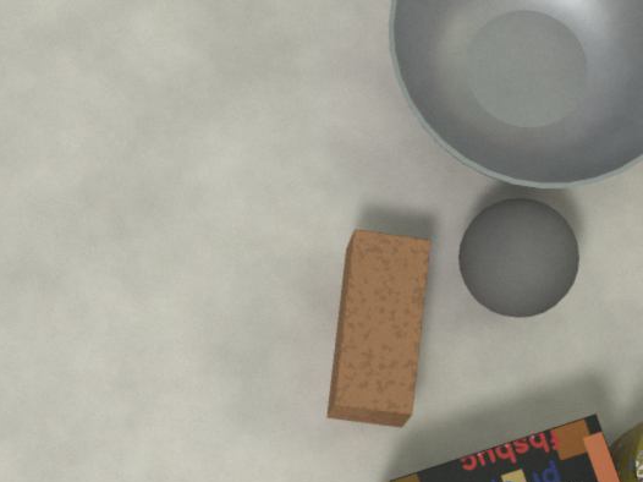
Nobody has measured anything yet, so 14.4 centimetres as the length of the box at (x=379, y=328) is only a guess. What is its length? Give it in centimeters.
10.5
